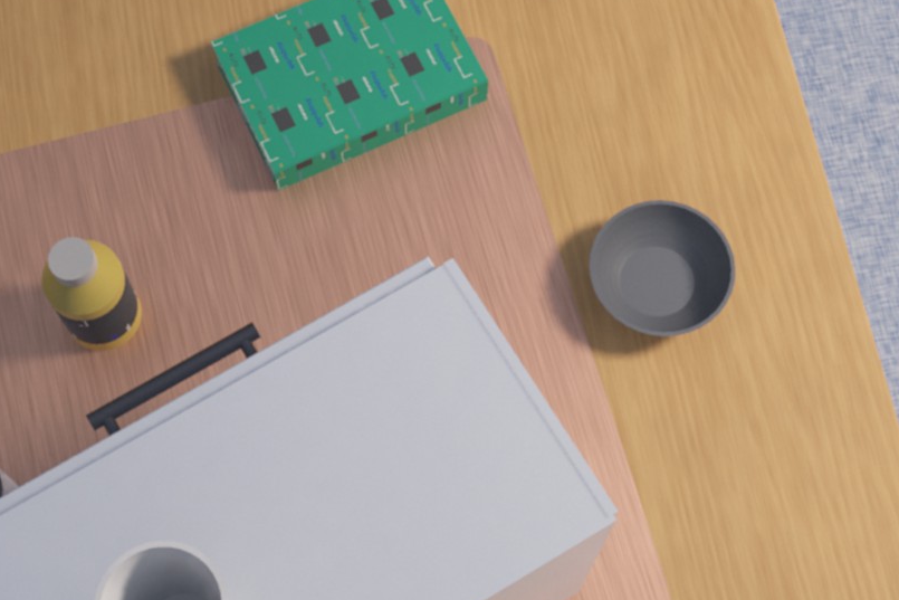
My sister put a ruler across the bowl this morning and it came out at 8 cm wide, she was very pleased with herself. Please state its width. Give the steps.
Real size ≈ 8.0 cm (your figure)
Answer: 8.0 cm
